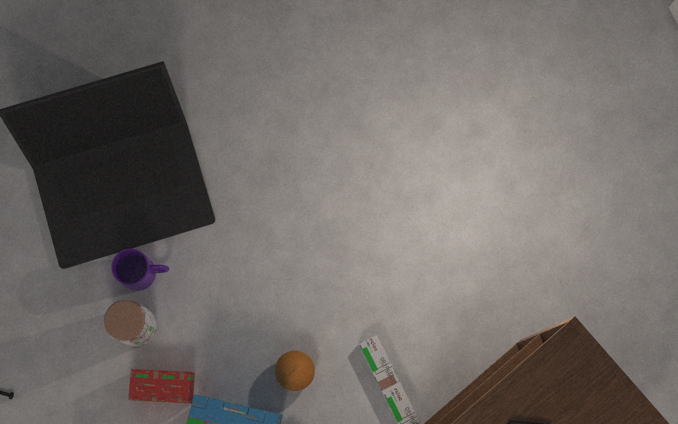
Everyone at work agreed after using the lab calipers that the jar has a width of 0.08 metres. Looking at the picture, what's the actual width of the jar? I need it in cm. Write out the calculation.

Actual size = 8.0 cm (your figure)
So the width is 8.0 cm.
